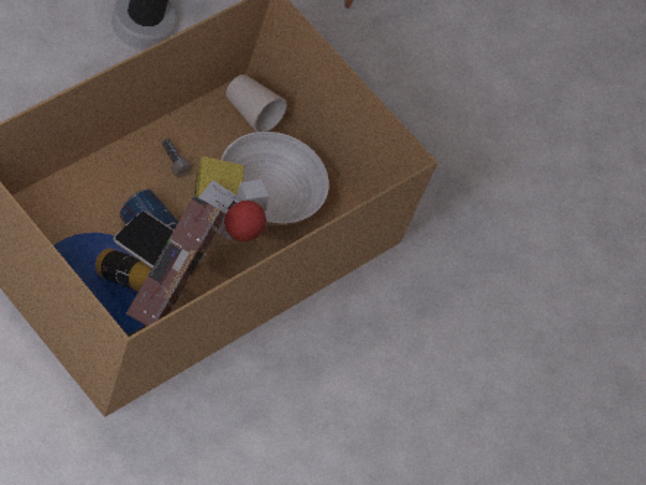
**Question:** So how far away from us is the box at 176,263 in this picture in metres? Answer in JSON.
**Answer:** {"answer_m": 3.19}

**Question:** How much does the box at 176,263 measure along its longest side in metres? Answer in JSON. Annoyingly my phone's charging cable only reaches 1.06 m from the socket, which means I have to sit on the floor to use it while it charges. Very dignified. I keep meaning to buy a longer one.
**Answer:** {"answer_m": 0.2}

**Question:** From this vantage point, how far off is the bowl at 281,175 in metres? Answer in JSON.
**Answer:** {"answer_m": 3.54}

